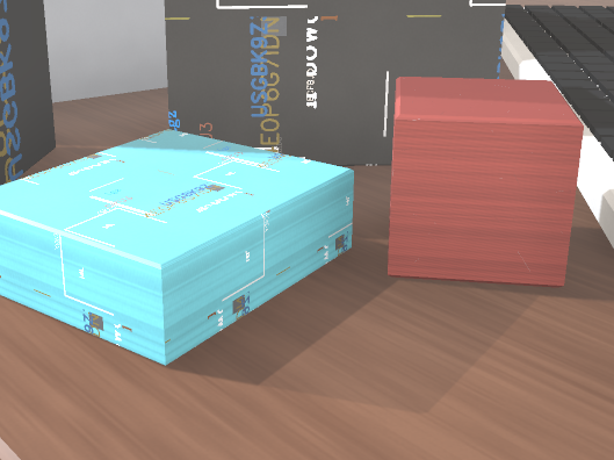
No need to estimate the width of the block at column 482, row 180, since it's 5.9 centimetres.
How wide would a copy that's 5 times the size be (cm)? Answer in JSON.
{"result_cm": 29.5}

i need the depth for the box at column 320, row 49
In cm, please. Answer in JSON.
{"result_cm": 39.8}

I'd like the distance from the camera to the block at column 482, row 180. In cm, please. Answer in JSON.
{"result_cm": 28.6}

